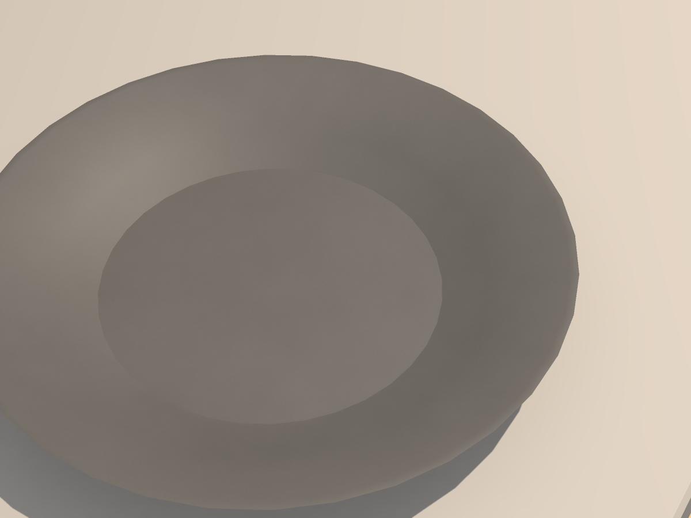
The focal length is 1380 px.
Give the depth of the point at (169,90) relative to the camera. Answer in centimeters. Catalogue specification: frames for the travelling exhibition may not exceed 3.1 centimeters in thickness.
55.4 cm or so.
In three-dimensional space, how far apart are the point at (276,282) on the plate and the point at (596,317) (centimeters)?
11.7 cm or so.
